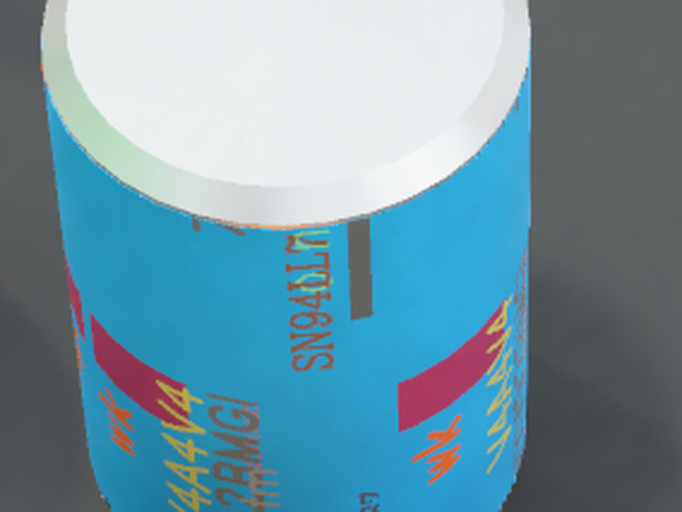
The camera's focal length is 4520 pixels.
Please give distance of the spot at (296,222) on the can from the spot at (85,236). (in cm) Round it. They're about 4 cm apart.
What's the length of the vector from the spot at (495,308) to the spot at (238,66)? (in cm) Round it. The distance is about 6 cm.
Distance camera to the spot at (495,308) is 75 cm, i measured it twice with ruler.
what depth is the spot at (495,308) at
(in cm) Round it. 75 cm.
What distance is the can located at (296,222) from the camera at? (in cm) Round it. 70 cm.
